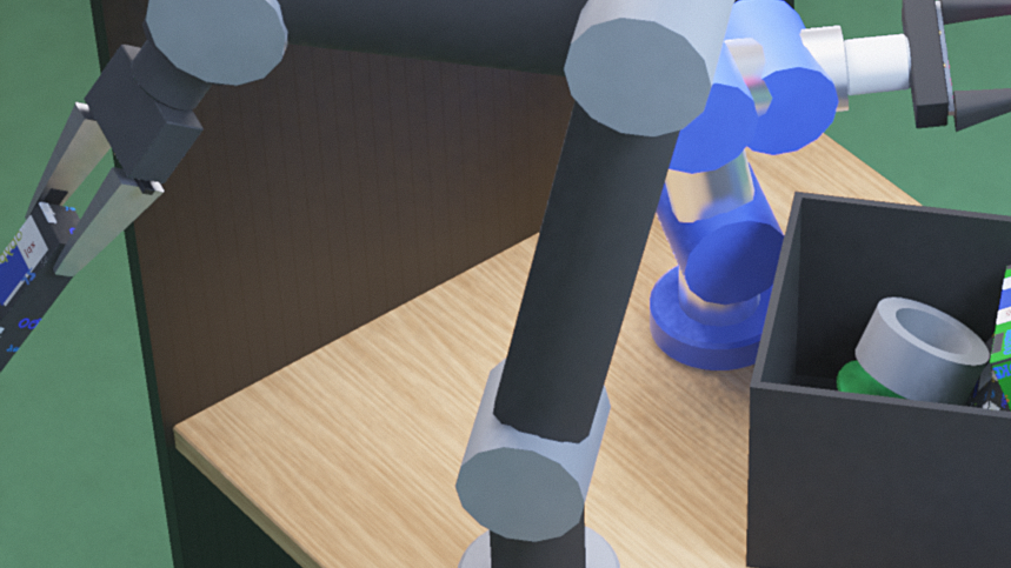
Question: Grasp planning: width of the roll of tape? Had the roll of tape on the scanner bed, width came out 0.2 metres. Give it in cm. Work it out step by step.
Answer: Real span = 20.0 cm (as stated)
So the width is 20.0 cm.
